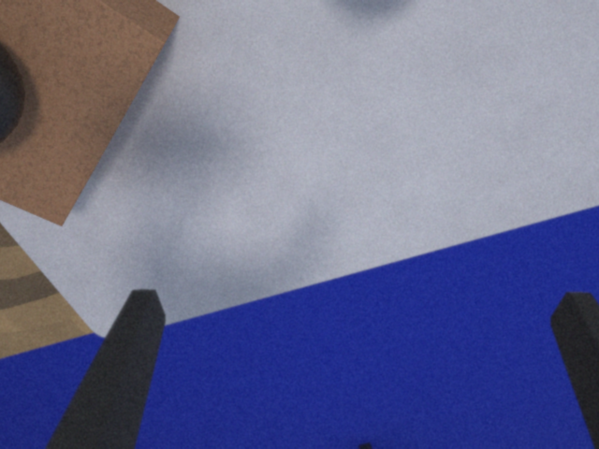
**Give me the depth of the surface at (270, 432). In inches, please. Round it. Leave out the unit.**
70

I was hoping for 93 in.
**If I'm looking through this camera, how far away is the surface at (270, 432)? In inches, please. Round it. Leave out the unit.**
70

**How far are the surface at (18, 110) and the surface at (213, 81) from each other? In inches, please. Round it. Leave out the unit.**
5

